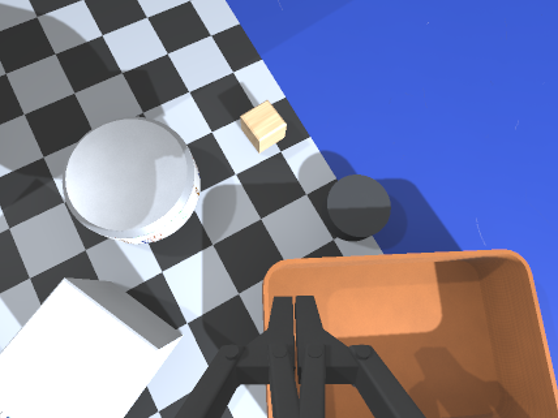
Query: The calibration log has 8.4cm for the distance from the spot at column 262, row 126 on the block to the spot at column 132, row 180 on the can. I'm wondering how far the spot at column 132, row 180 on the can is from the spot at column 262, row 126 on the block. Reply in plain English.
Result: From what you told me, 8.4cm.
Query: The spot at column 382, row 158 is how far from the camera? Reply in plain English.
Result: That's 24.2cm.
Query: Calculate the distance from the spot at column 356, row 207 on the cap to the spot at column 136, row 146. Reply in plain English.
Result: 13.5cm
